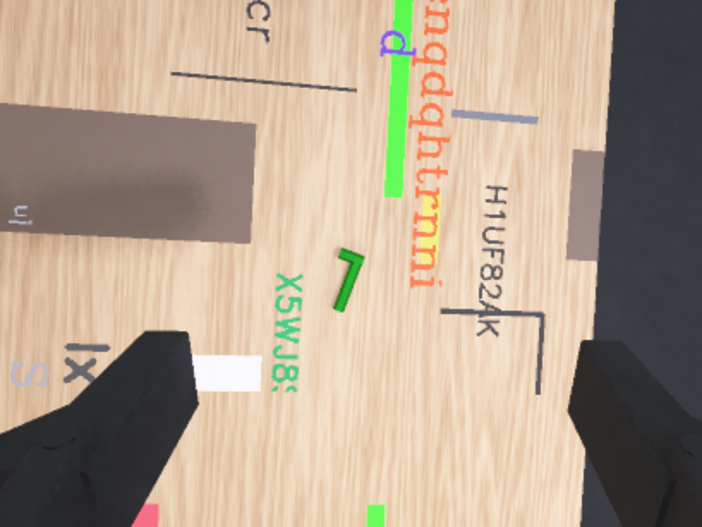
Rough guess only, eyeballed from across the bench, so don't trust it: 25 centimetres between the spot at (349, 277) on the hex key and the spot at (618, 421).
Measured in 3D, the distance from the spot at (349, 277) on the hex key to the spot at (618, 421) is 24.9 centimetres.
